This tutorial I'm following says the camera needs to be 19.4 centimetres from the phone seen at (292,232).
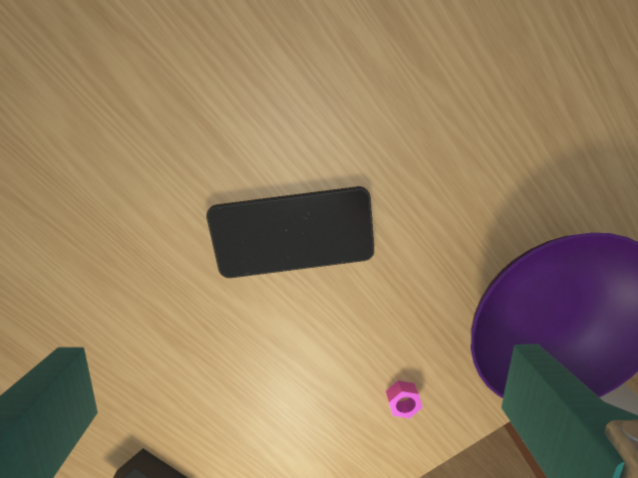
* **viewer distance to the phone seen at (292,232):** 34.1 centimetres
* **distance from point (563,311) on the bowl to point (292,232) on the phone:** 28.4 centimetres
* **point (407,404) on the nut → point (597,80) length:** 35.1 centimetres
